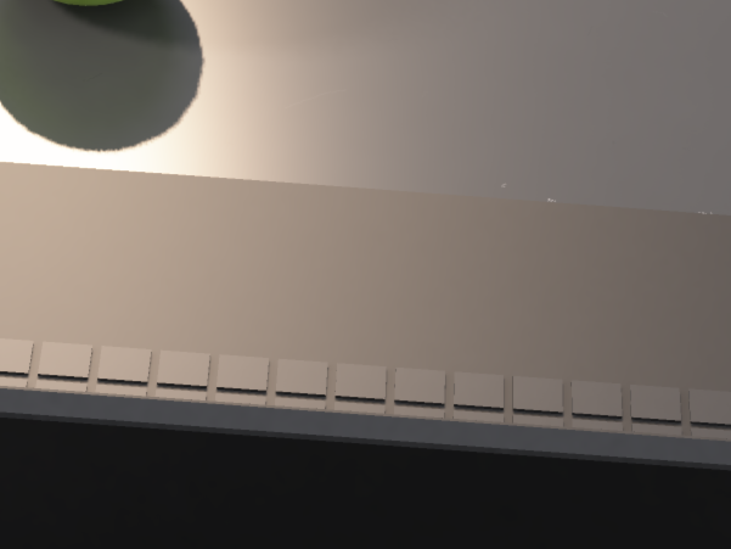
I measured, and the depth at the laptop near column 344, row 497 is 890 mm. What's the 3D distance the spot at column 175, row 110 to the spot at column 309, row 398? ~174 mm
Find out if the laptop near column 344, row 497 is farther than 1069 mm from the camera No
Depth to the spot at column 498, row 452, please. ~853 mm
